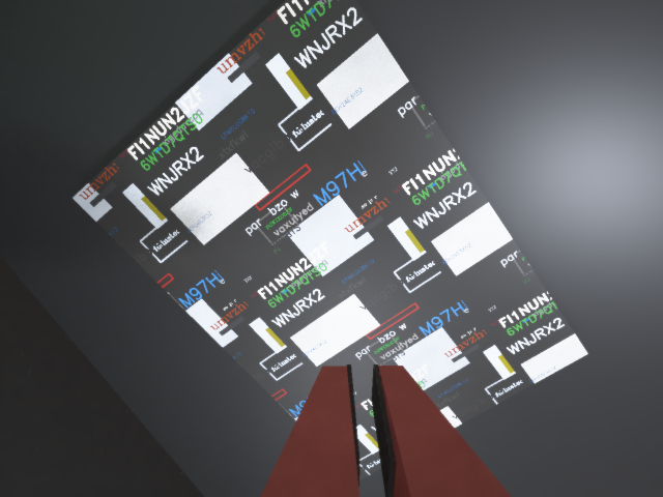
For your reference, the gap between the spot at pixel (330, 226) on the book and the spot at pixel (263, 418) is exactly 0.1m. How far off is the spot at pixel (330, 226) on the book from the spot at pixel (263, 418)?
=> 0.1m
